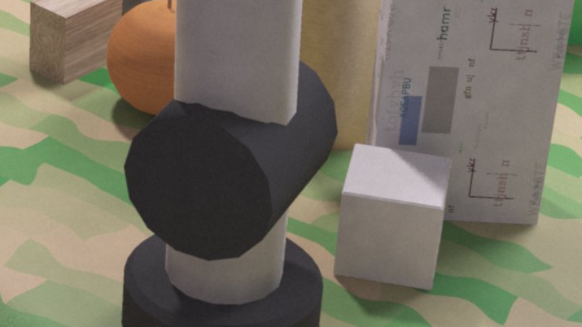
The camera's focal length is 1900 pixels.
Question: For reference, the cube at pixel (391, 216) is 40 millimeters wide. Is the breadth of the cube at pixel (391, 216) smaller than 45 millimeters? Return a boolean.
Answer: true

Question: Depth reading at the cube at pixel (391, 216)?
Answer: 747 millimeters

